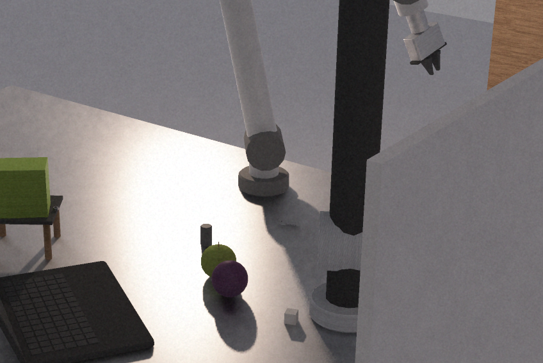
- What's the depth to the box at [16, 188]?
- About 2.1 metres.
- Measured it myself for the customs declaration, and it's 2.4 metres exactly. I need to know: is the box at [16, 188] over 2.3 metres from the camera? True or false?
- true
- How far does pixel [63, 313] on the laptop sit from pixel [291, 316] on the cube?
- I get 0.5 metres.
